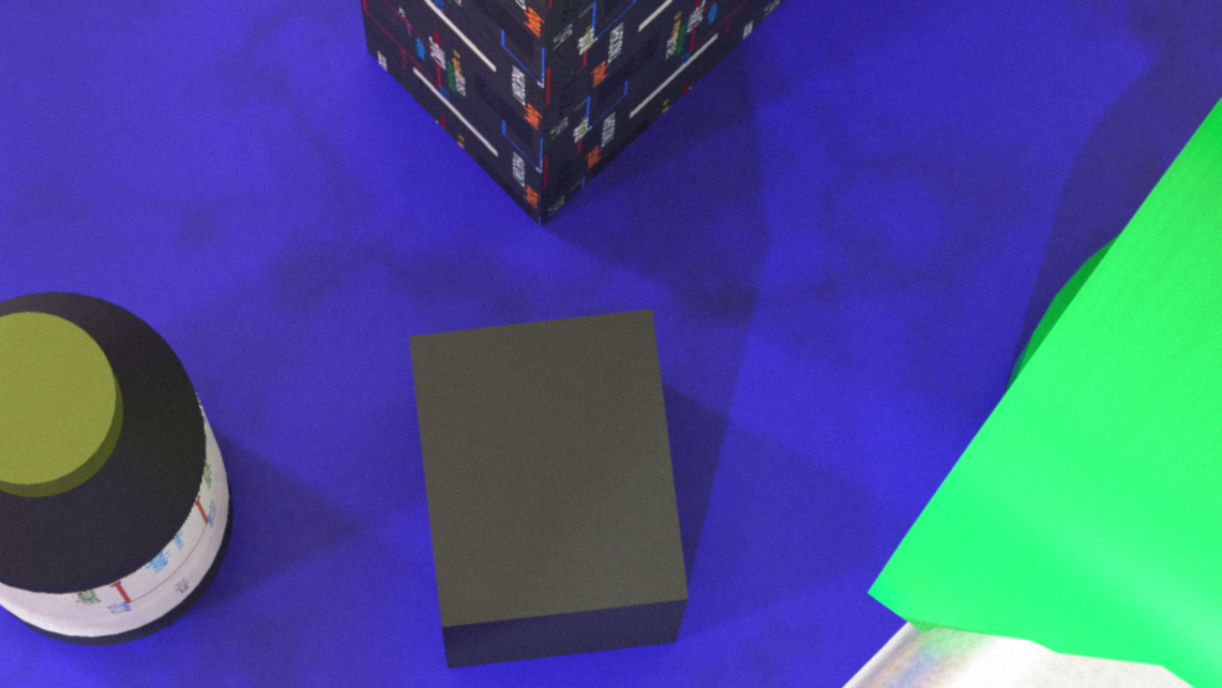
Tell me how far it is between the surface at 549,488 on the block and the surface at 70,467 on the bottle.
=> Approx. 0.101 m
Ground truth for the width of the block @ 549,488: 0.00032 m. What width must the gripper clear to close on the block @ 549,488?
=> 0.00032 m can't be right. It looks like about 0.046 m.
